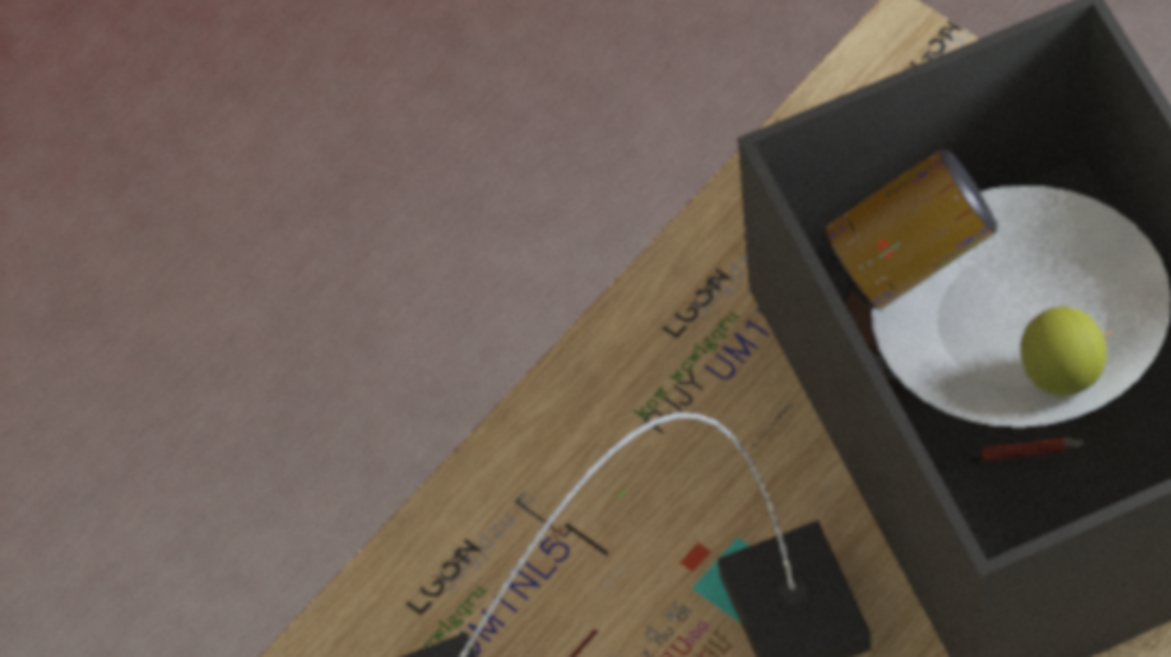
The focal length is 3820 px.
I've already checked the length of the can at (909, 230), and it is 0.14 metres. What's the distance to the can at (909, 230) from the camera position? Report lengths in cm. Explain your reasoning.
True size = 14.0 cm (as stated)
Opposite edges: (845, 273), (974, 187)
Size in the image = √((974 - 845)² + (273 - 187)²) = 155 px
Depth = focal length · true size / size in the image = 3820 · 14.0 / 155 = 345.0 cm
